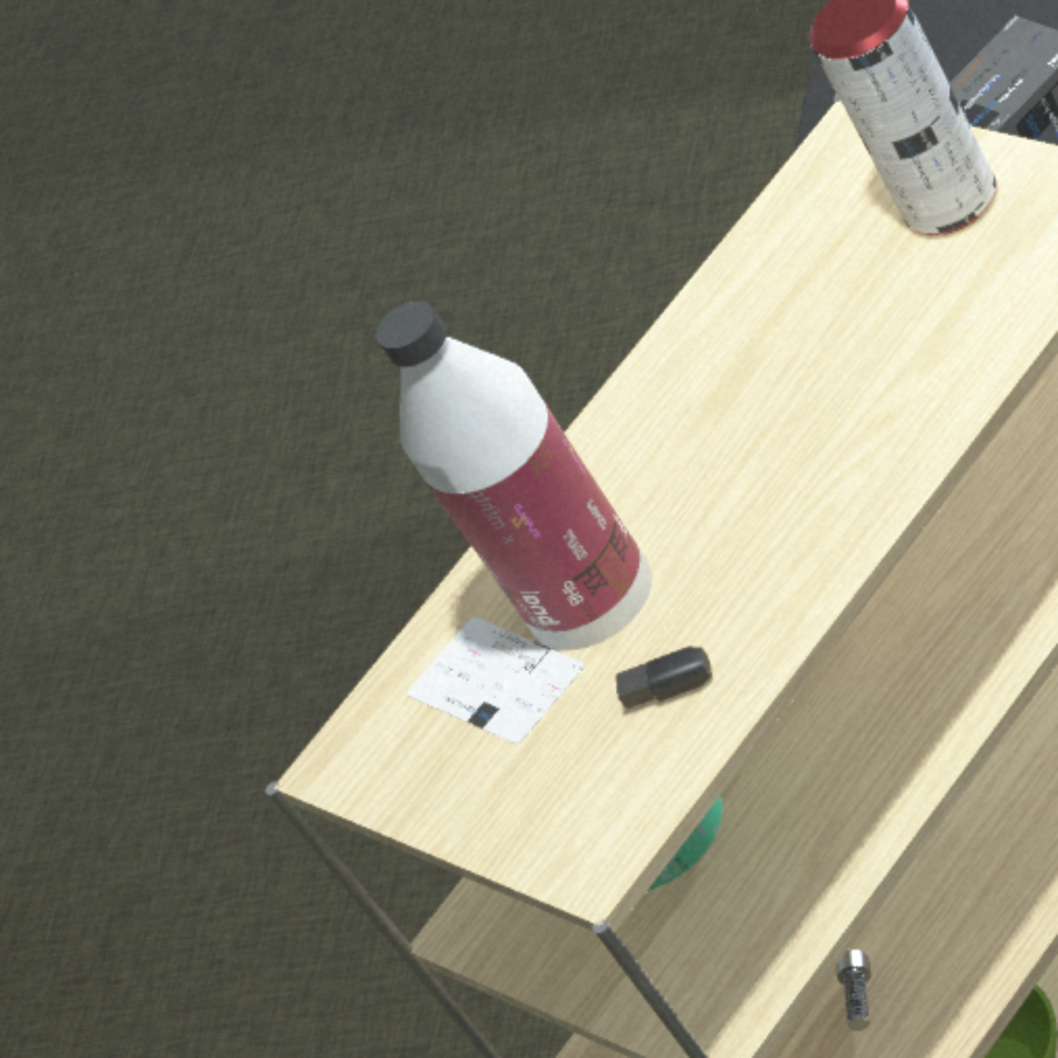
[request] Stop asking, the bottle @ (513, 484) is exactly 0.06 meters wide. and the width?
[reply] 0.06 meters
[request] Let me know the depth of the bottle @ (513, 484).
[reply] 1.67 meters
